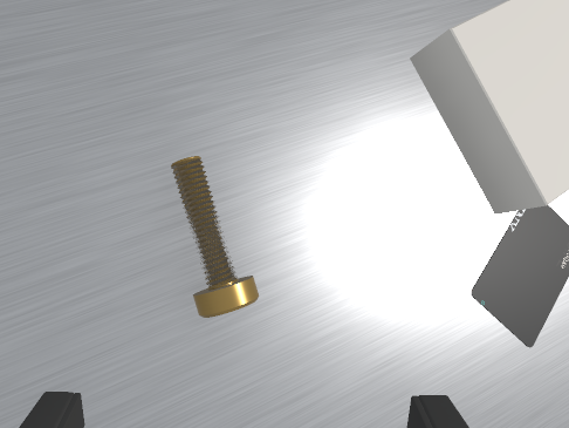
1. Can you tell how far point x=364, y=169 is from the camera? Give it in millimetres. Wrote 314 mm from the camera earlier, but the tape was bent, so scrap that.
Roughly 280 mm.
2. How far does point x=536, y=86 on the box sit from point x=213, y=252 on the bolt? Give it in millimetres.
Estimated: 210 mm.
